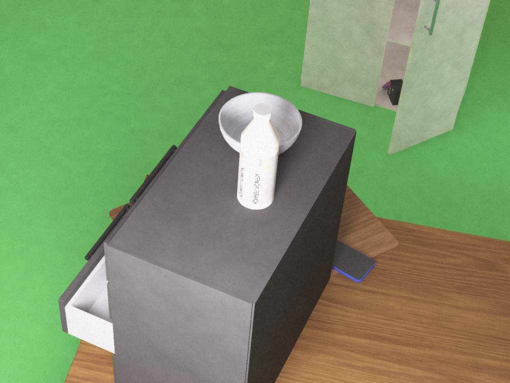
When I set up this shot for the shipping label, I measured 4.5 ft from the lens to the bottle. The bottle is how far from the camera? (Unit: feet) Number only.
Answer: 4.5
